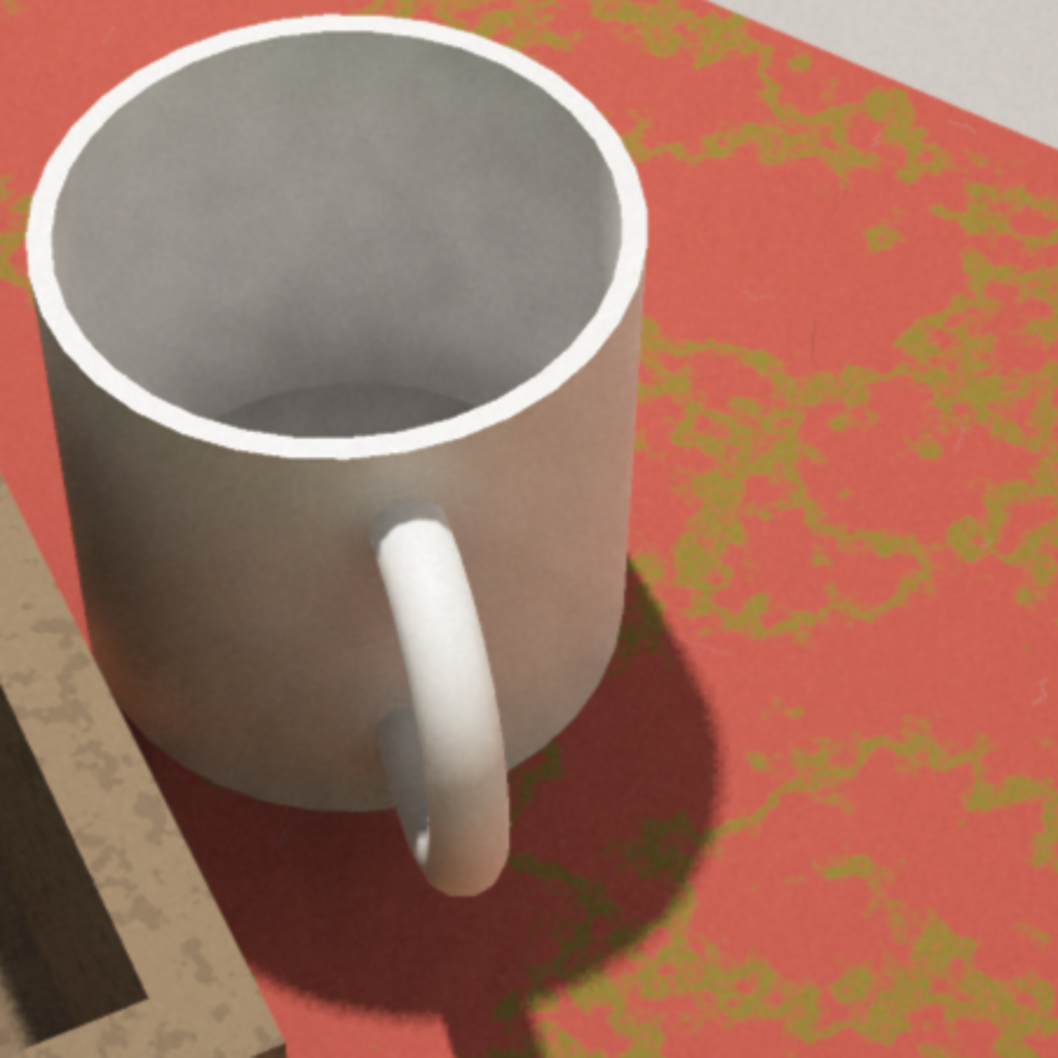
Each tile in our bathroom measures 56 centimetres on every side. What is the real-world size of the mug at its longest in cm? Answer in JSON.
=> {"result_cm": 10.8}
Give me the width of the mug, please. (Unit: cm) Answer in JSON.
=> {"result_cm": 7.6}
